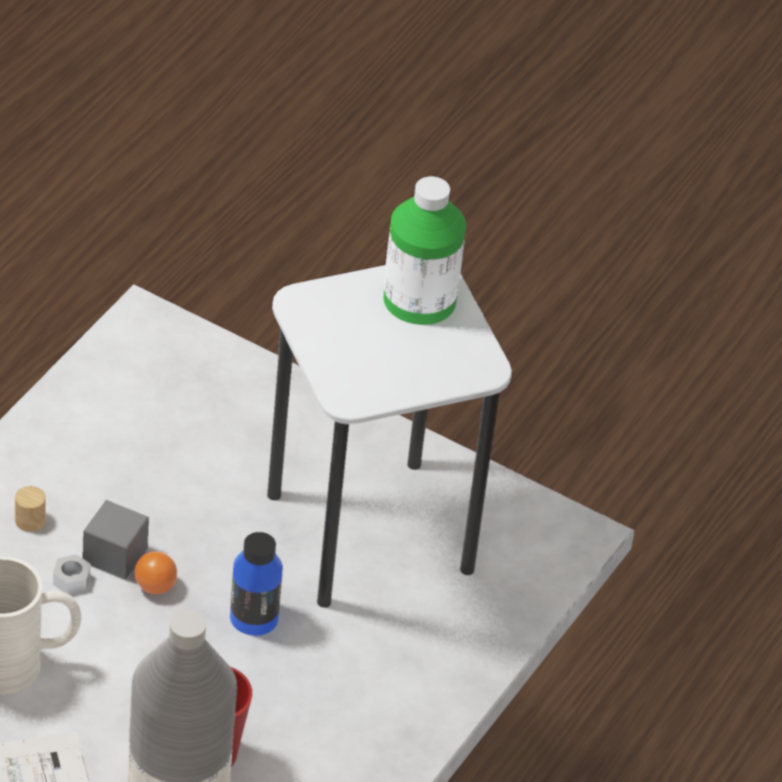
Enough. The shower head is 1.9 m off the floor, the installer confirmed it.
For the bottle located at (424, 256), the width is 0.07 m.
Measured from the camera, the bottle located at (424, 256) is 3.36 m away.
